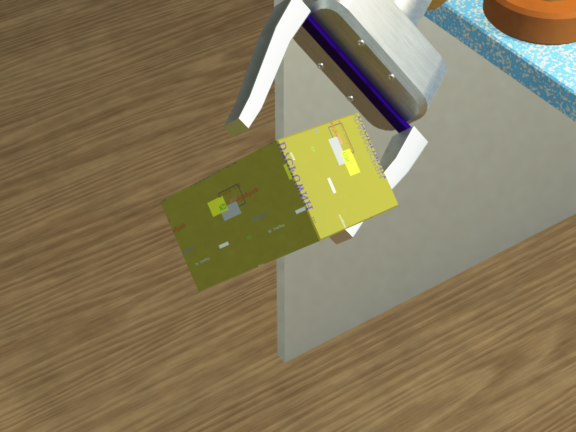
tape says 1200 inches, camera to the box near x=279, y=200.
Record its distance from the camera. I think there's been a mix-up: it looks like 29.1 inches, not 1200 inches.
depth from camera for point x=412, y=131 35.1 inches
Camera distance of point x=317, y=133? 29.6 inches
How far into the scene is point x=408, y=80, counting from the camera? 34.7 inches
